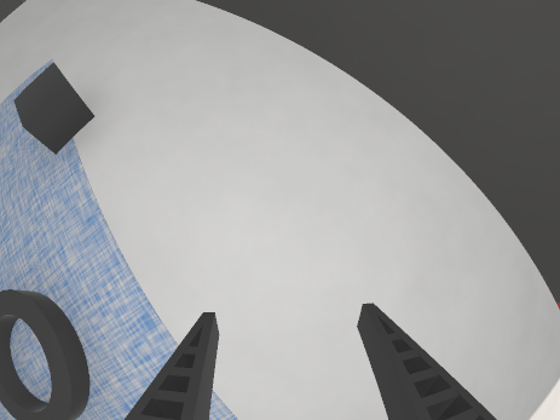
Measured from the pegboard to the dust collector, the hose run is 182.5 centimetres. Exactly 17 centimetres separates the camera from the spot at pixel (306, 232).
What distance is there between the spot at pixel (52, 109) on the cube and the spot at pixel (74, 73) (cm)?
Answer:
10.5
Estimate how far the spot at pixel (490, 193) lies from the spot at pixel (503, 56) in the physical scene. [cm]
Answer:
22.4
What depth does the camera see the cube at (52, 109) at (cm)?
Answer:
13.6
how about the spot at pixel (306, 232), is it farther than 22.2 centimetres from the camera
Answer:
No
